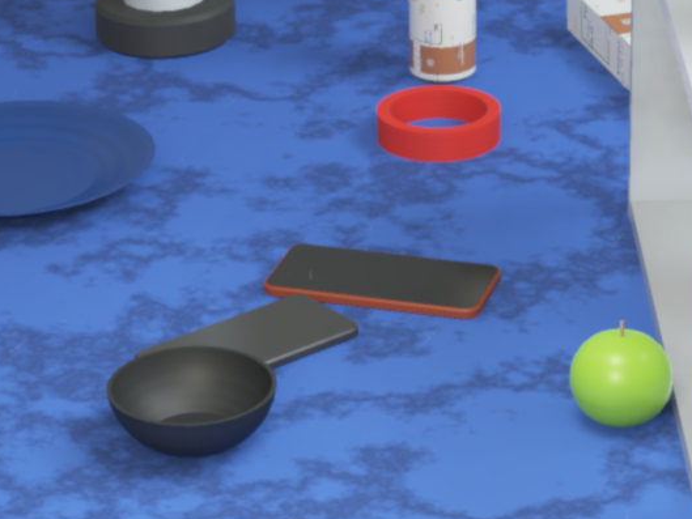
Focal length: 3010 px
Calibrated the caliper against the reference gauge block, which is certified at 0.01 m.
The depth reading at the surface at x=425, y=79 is 2.42 m.
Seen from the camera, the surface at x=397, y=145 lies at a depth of 2.29 m.
